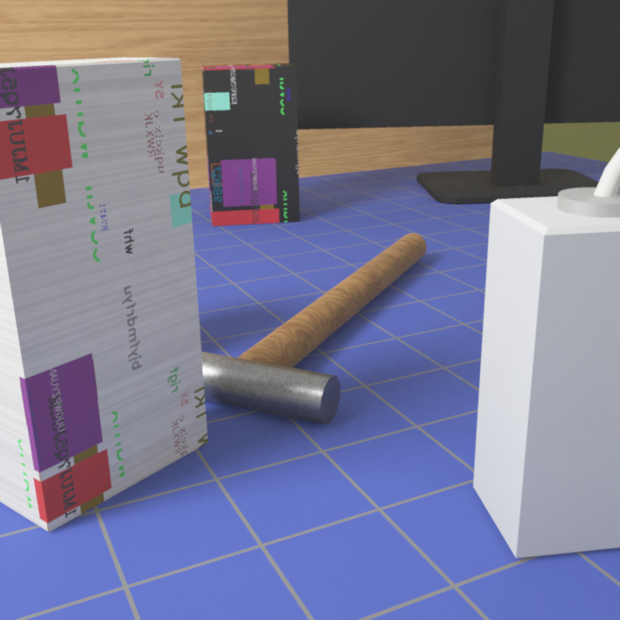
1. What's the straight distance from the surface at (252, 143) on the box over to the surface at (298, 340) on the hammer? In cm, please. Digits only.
39.4
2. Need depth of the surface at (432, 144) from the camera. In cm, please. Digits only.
132.9
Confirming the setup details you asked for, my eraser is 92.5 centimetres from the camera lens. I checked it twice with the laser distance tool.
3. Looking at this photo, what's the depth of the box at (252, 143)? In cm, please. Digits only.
81.3
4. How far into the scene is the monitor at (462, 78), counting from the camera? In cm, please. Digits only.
94.6
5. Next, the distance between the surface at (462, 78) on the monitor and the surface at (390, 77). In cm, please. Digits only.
8.8
